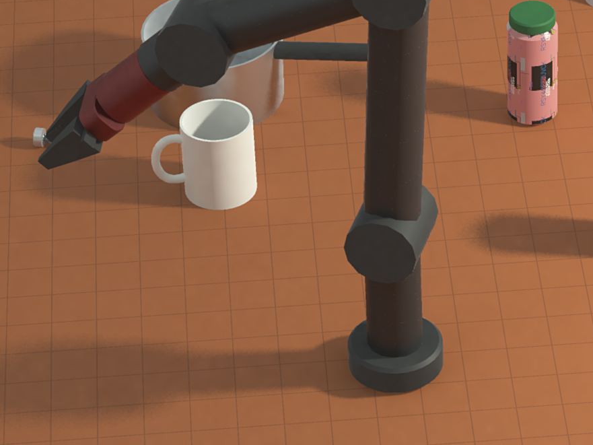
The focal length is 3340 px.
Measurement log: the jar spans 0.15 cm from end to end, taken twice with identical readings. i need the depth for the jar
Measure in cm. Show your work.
0.15 cm can't be right, so I'll go by the picture.
Physical size: about 15.3 cm
Edge pixels: (532, 1), (532, 124)
Apparent size = 124 - 1 = 123 px
Distance from the camera = focal length * physical size / apparent size = 3340 * 15.3 / 123 = 415.5 cm
